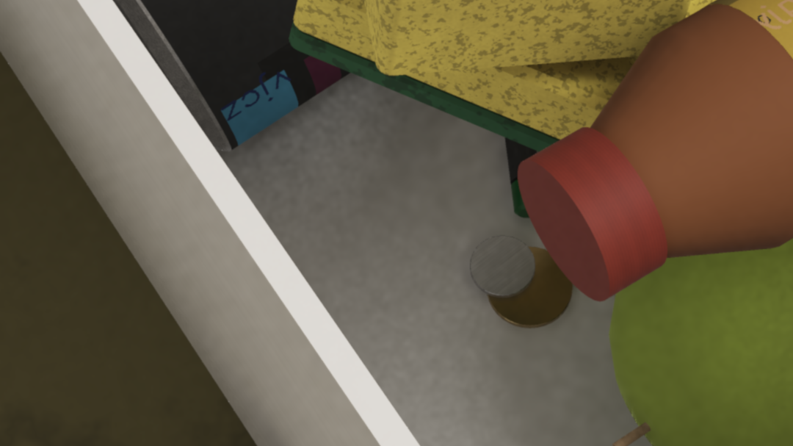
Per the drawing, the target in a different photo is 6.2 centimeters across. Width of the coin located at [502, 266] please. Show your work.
Depth ≈ 52.4 cm
Opposite edges: (470, 266), (534, 266)
Size in pixels = 534 - 470 = 64 px
Focal length ≈ 1830 px
Real size = depth · size in pixels / focal length = 52.4 · 64 / 1830 = 1.8 cm
